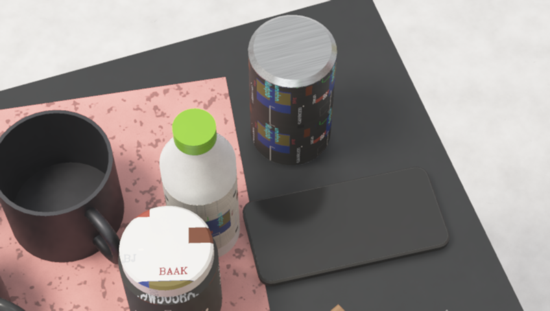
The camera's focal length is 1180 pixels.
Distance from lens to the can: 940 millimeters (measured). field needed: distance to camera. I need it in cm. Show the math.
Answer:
Distance from the camera = 94.0 cm (from the question)
No estimate is needed, so the answer is 94.0 cm.
